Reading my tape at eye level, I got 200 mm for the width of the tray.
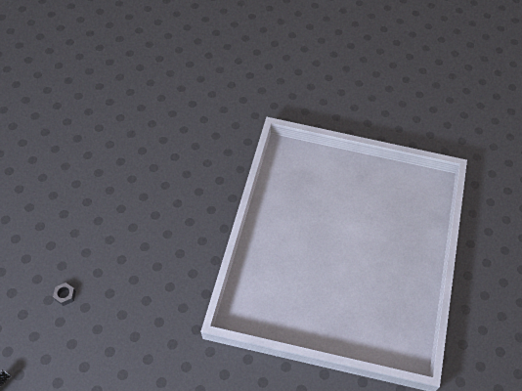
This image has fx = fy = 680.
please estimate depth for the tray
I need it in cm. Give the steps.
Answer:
Real size = 20.0 cm (from the question)
Opposite edges: (233, 226), (451, 276)
Apparent size = √((451 − 233)² + (276 − 226)²) = 224 px
Depth = focal length × real size / apparent size = 680 × 20.0 / 224 = 60.7 cm
